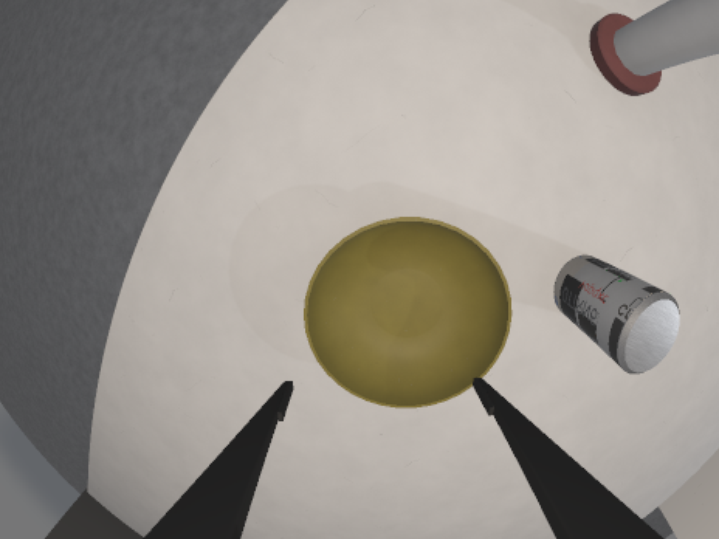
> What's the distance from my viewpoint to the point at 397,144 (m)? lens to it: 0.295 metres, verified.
Depth: 0.295 metres.
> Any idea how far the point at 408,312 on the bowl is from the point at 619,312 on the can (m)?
I get 0.205 metres.
